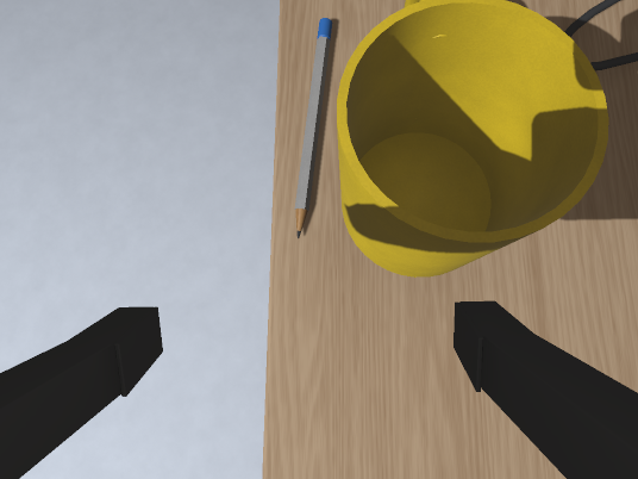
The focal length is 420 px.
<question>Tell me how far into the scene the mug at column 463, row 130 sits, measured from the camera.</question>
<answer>Roughly 8.1 inches</answer>
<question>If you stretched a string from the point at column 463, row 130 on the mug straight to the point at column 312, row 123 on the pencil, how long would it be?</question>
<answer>Roughly 3.1 inches</answer>
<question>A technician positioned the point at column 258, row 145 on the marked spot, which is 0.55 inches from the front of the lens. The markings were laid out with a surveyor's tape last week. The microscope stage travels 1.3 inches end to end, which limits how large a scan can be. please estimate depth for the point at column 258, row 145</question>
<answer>Roughly 46.6 inches. The 0.55 inches figure must have the wrong number or unit.</answer>
